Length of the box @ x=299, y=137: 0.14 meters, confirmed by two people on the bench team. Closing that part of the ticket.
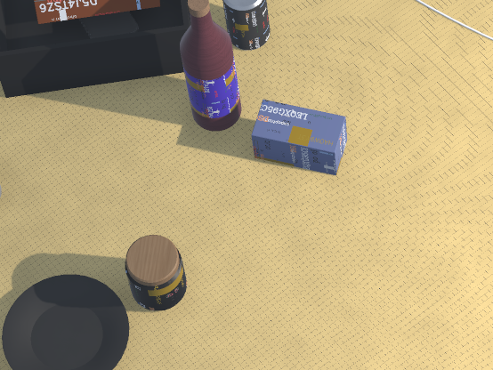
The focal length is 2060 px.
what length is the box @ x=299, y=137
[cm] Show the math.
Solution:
Actual span = 14.0 cm (given)
So the length is 14.0 cm.
